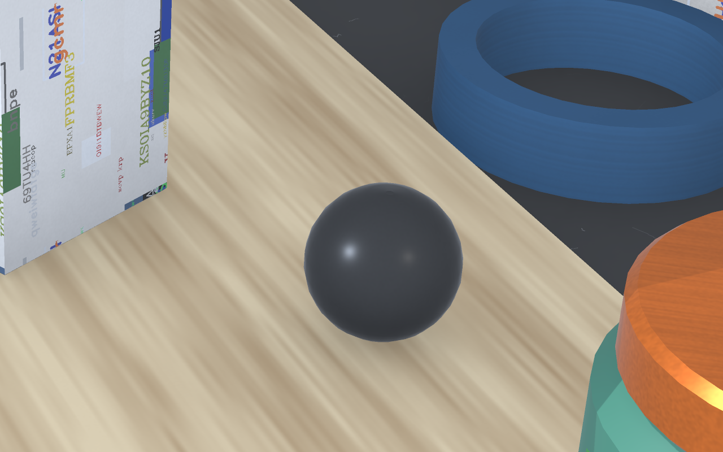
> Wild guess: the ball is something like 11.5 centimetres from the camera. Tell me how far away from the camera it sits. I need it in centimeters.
44.7 centimetres
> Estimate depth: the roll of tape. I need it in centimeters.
54.9 centimetres
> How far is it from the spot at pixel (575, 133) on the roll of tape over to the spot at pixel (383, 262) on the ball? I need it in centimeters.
12 centimetres
